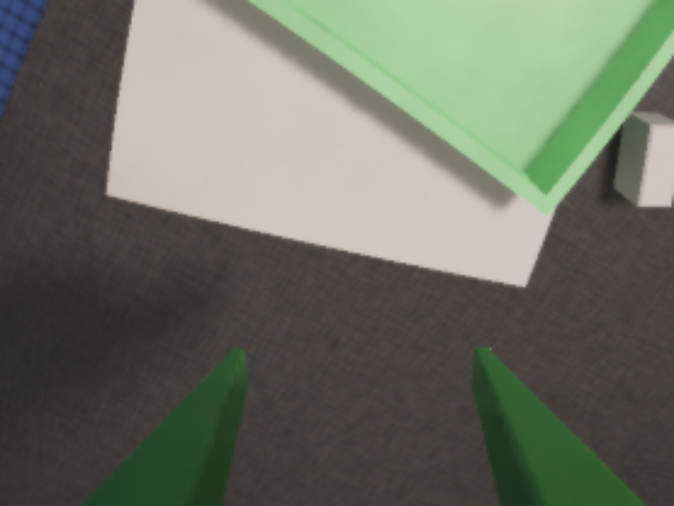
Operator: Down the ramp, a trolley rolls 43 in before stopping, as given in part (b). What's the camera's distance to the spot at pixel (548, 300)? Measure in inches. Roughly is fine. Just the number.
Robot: 13
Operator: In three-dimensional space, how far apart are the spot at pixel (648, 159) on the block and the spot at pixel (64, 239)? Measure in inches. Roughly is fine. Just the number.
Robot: 12
